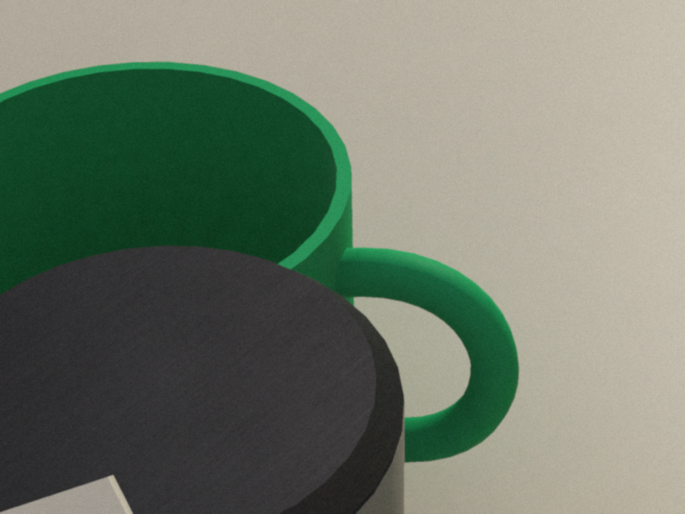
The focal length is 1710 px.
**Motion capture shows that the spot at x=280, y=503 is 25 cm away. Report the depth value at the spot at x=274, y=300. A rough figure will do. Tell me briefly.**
Depth: 29 cm.

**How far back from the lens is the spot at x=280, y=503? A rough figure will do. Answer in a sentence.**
The answer is 25 cm.

